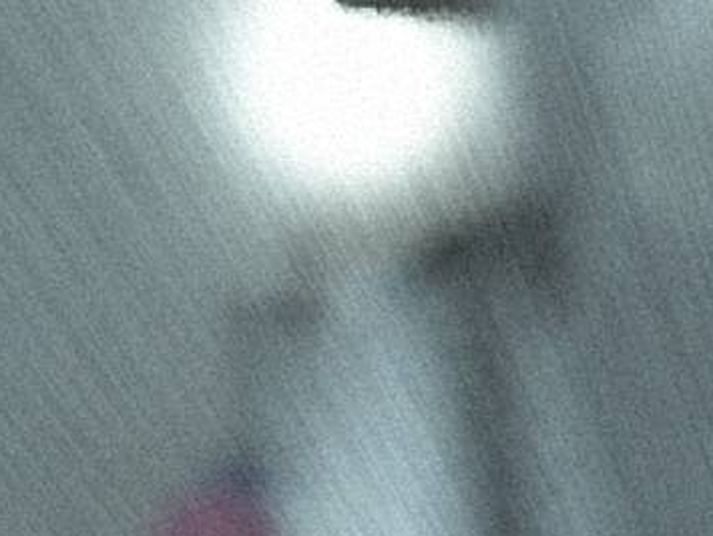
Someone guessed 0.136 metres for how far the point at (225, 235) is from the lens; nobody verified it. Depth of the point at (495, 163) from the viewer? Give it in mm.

151 millimetres

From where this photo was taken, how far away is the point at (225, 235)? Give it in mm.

159 millimetres

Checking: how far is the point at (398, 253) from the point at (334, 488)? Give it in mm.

60 millimetres

